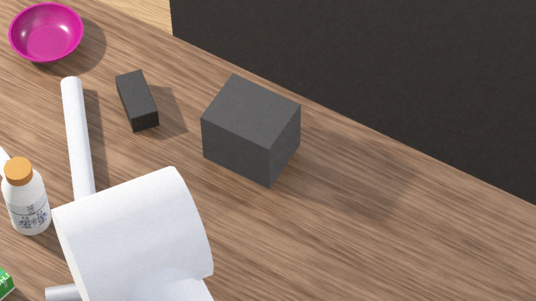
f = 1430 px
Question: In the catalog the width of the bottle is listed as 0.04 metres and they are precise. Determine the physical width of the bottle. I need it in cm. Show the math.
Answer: Real span ~ 4.0 cm (as stated)
There's nothing to calculate: the width is 4.0 cm.
